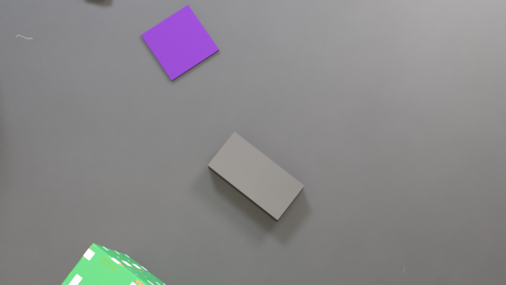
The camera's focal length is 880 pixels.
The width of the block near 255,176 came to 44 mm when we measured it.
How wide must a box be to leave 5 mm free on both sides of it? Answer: 54 mm.
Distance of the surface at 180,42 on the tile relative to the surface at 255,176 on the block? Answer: 161 mm.
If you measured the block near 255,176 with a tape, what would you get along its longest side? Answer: 86 mm.
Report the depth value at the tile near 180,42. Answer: 892 mm.
